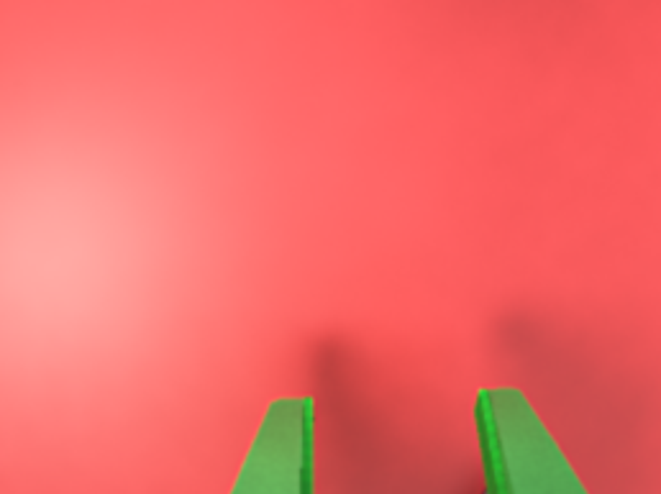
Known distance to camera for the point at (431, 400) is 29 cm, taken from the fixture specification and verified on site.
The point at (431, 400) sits 29 cm from the camera.
